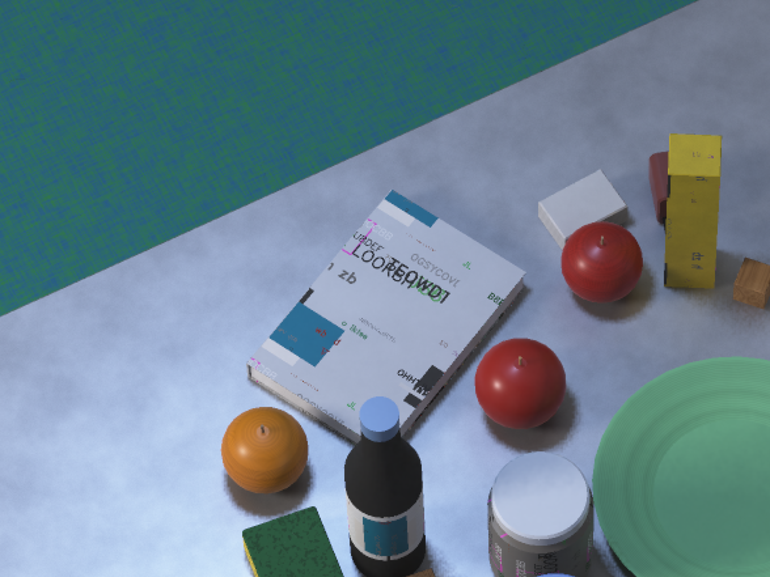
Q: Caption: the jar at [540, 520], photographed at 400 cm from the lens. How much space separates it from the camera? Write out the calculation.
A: Distance from the camera ≈ 400.0 cm, as given
So the depth is 400.0 cm.
